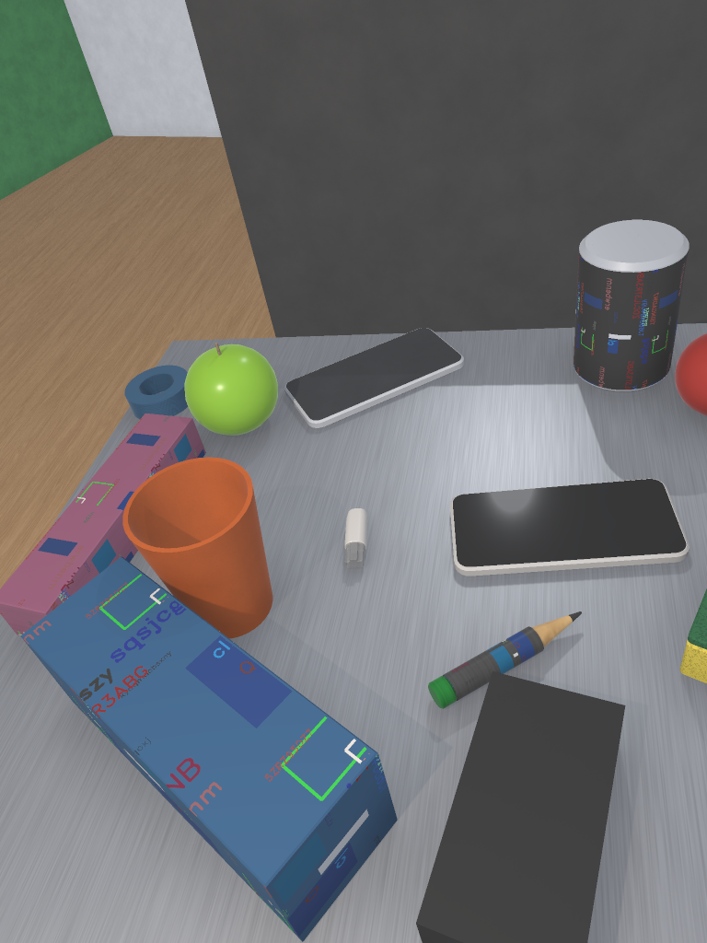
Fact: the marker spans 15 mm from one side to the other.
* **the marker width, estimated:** 15 mm.
